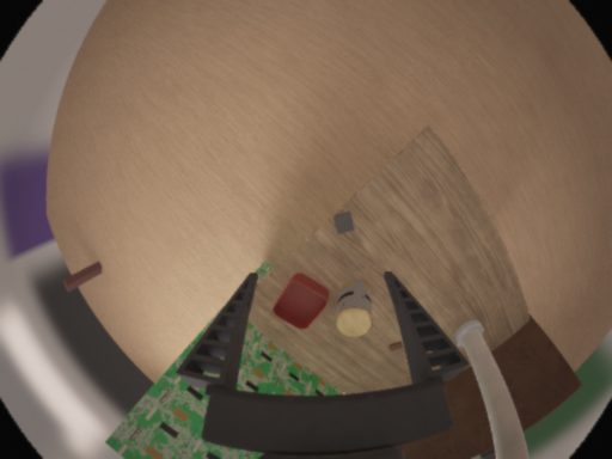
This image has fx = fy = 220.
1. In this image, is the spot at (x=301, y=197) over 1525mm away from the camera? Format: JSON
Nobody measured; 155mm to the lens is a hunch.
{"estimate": false}
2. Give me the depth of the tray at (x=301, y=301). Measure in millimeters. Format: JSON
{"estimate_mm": 514}
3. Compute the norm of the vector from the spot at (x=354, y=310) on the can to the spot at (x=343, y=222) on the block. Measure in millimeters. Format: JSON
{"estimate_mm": 164}
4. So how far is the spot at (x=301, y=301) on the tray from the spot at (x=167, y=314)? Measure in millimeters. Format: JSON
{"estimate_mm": 1827}
